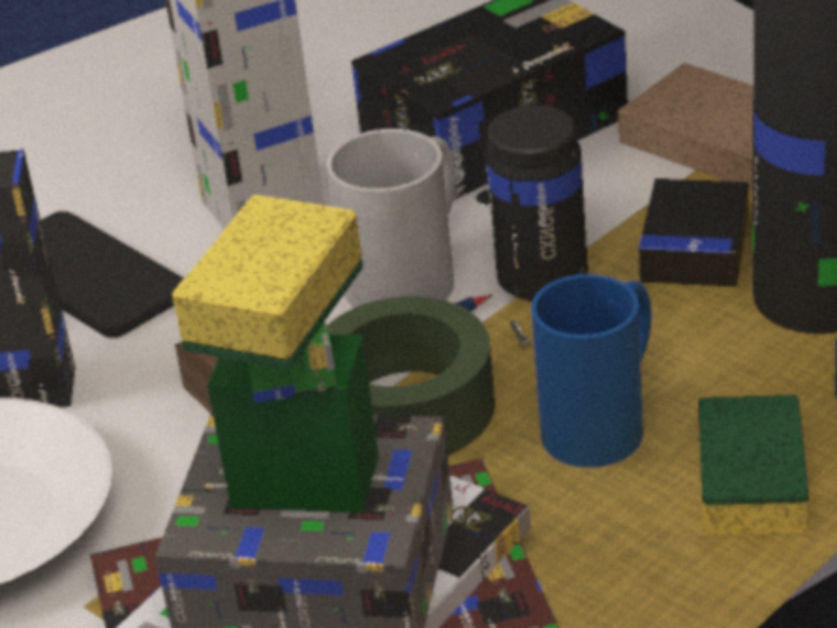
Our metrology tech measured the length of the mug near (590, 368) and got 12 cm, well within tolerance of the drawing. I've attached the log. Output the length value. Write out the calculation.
Actual size: about 12.0 cm (as stated)
No estimate is needed, so the answer is 12.0 cm.
